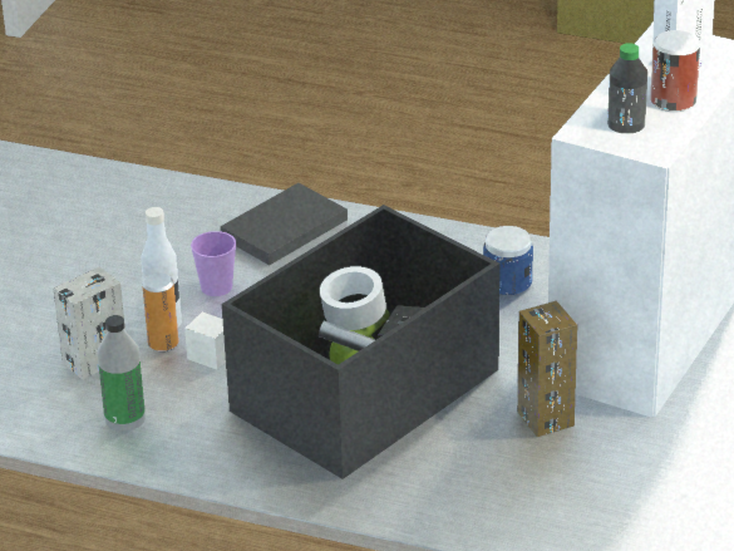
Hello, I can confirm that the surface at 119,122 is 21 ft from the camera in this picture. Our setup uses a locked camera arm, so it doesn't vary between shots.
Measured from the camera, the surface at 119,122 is 21 ft away.
